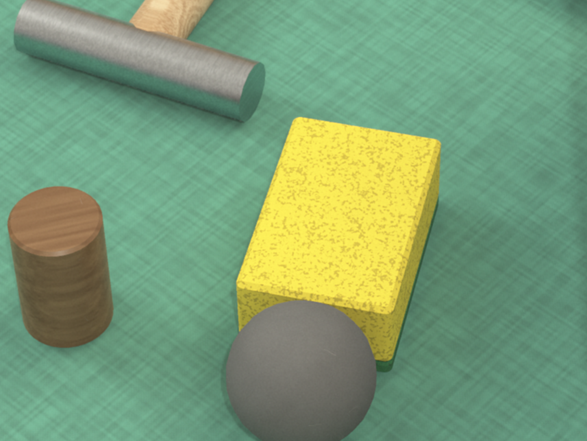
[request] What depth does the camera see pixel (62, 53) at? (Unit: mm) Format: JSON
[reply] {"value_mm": 997}
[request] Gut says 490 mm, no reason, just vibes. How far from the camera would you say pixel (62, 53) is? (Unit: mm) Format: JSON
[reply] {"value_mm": 997}
